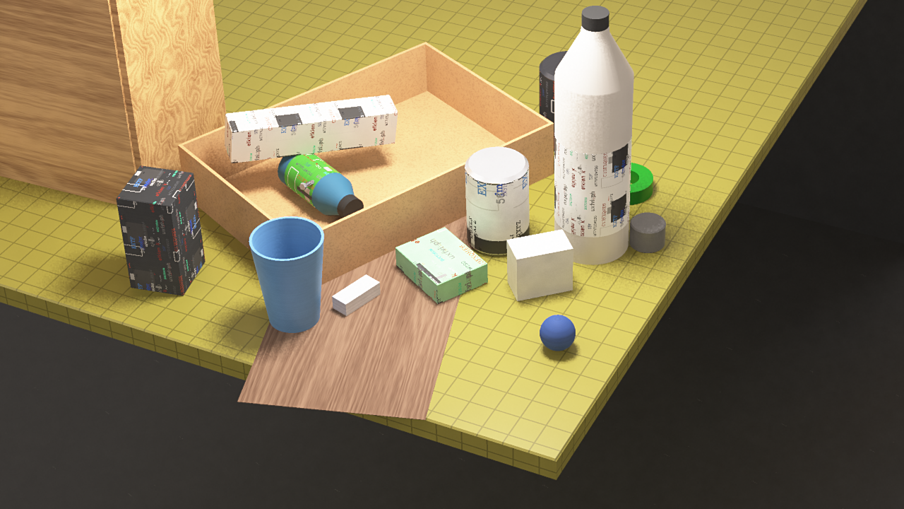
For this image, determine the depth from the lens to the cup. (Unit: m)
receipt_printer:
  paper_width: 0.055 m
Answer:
2.03 m
